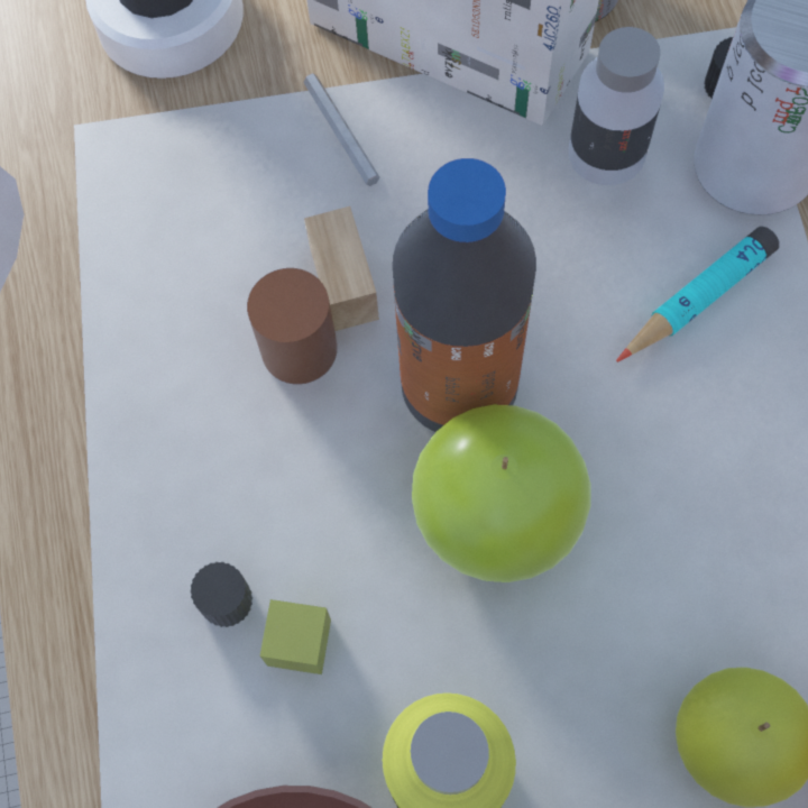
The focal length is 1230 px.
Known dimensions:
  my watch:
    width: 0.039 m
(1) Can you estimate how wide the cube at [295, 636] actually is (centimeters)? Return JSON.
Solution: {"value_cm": 3}
